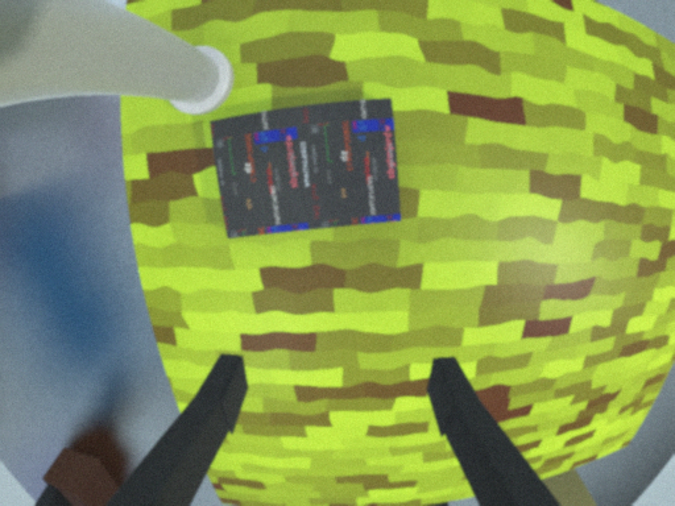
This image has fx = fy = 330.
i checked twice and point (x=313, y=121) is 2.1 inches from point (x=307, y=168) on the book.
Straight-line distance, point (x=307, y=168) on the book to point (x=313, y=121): 2.1 inches.
